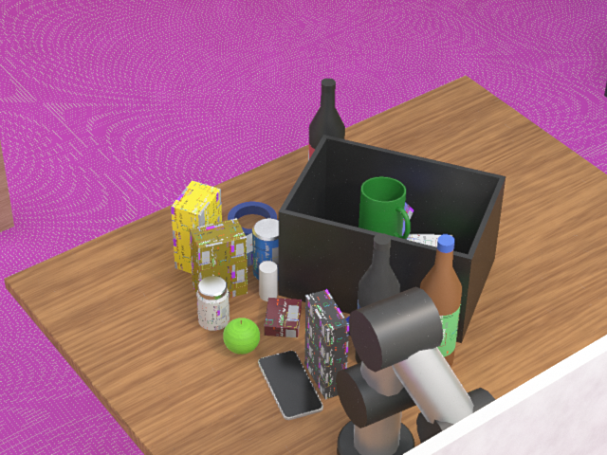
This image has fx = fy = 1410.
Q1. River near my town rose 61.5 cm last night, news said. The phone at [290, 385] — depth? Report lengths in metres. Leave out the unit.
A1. 2.63

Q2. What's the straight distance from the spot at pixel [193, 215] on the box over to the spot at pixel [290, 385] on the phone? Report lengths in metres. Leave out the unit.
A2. 0.4

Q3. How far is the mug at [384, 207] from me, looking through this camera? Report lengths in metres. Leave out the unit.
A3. 2.67

